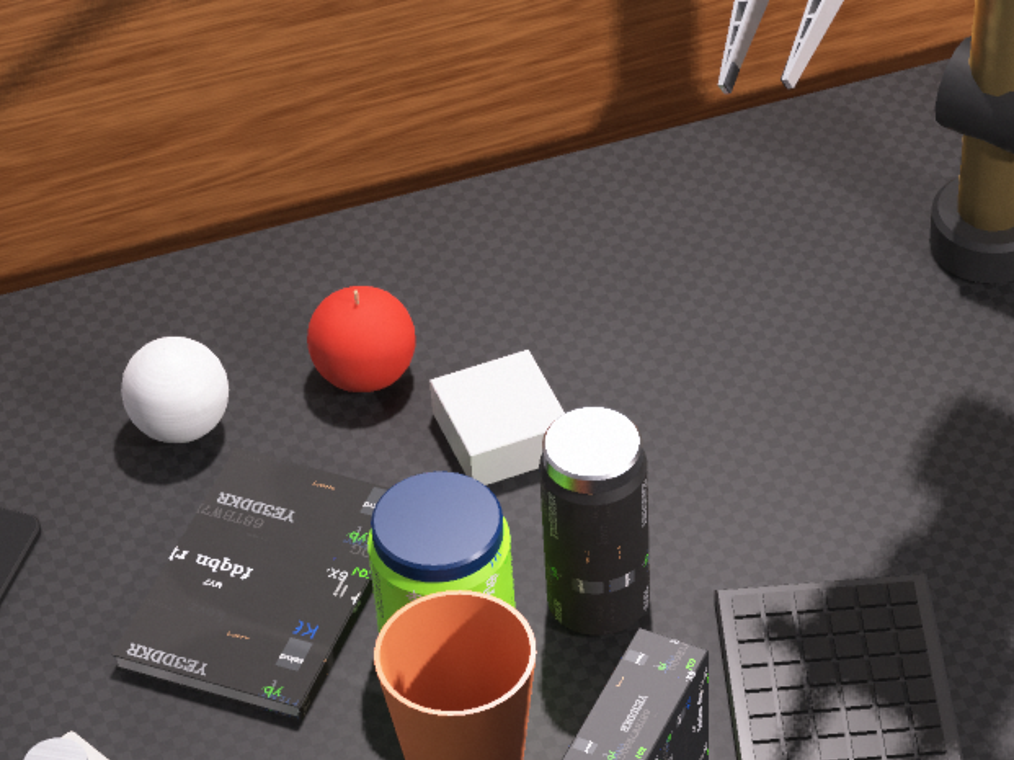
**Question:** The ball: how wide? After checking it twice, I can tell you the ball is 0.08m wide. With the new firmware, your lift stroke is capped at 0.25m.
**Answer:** 0.08m.

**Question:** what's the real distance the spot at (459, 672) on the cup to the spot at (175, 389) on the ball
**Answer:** 0.36m.

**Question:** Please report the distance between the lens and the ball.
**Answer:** 2.4m.

